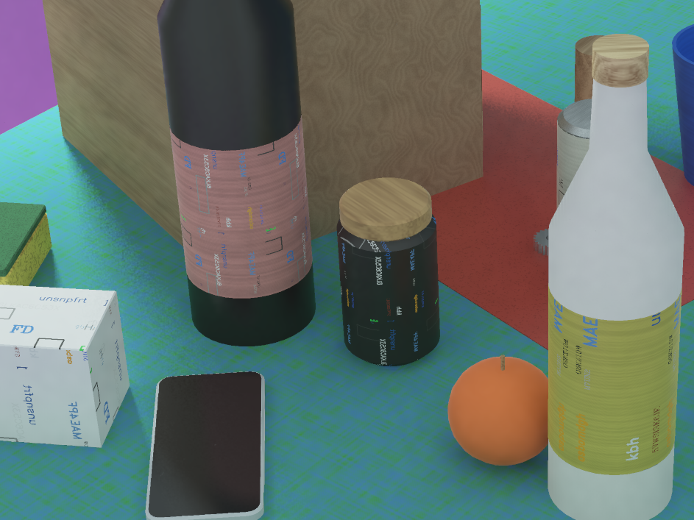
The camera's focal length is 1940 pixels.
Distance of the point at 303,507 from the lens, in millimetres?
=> 1190 mm
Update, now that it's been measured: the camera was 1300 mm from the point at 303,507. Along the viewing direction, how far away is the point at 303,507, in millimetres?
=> 1300 mm
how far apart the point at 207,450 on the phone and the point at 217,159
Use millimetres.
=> 206 mm
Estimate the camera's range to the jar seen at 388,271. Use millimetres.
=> 1378 mm
